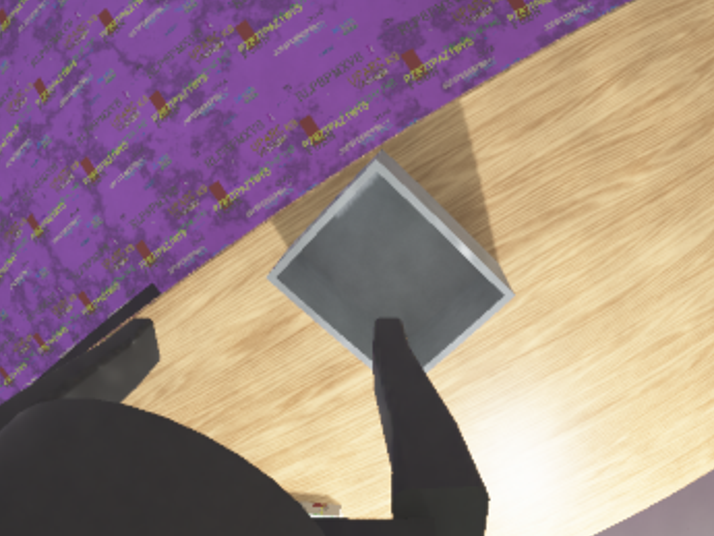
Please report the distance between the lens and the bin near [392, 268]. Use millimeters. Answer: Along the camera's viewing axis, the bin near [392, 268] is 509 mm out.
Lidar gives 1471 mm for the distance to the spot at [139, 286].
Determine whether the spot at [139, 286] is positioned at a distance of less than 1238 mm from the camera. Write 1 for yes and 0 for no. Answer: 0
